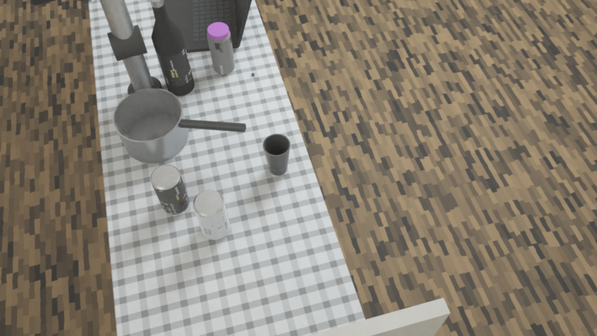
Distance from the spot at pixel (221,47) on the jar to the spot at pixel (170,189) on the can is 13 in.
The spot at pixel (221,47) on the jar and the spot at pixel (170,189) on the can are 13 in apart.
